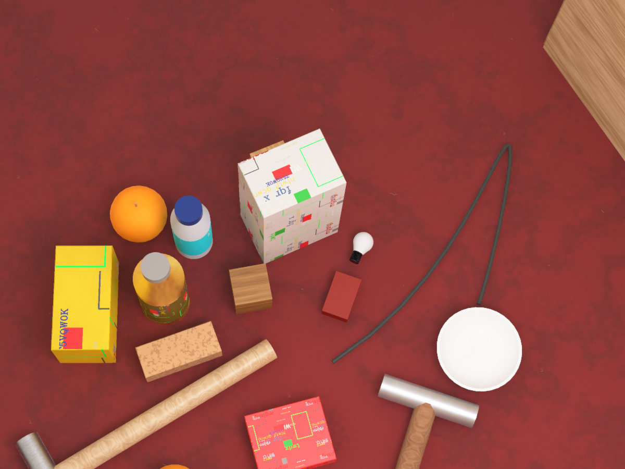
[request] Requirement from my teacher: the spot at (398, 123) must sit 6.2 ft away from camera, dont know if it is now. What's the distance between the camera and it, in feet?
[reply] 5.3
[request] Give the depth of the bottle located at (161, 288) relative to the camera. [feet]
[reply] 4.6
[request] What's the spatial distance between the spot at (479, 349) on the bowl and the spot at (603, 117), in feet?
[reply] 1
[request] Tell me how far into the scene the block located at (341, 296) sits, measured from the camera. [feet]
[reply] 5
